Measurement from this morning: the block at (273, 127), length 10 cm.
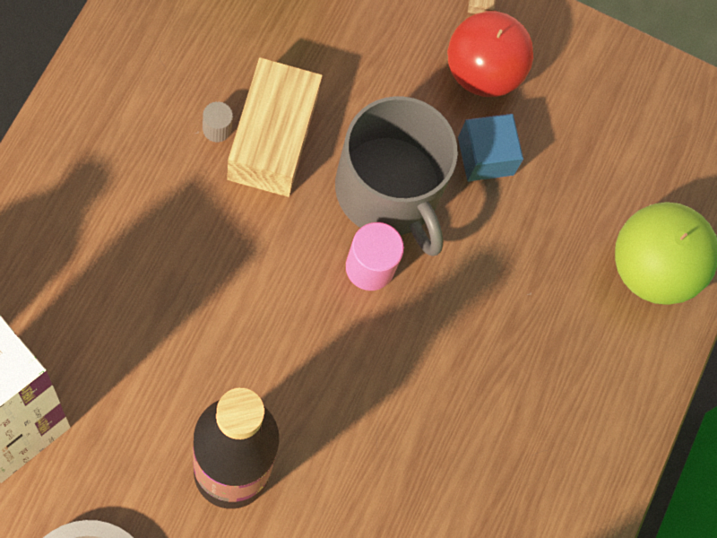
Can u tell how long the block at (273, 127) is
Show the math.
Actual size = 10.0 cm, as given
There's nothing to calculate: the length is 10.0 cm.
